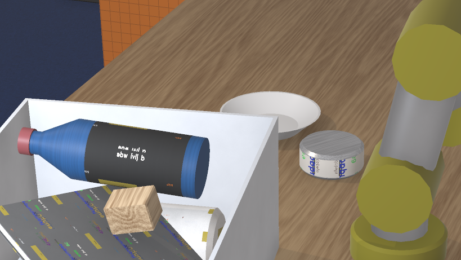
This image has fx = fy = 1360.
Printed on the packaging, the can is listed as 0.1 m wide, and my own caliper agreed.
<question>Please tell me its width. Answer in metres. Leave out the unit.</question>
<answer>0.1</answer>
